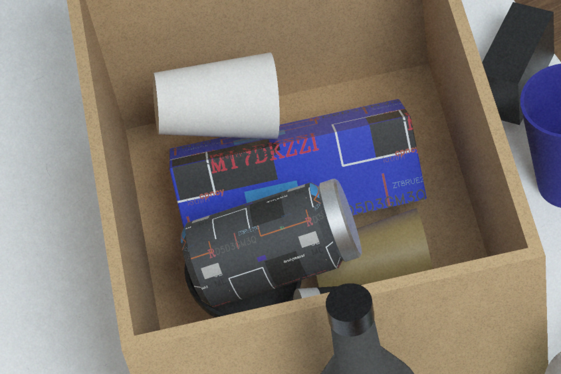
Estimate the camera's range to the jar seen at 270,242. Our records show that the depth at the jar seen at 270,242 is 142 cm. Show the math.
Depth ≈ 142.0 cm (given)
No estimate is needed, so the answer is 142.0 cm.
